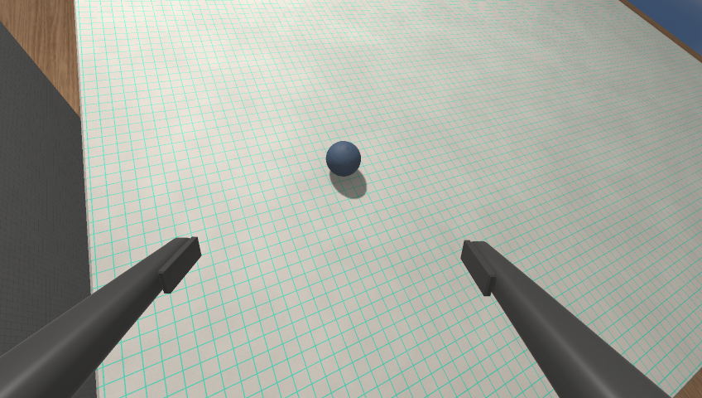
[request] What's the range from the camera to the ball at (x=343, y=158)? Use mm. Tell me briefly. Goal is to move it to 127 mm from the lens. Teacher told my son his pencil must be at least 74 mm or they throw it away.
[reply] 210 mm from the camera.
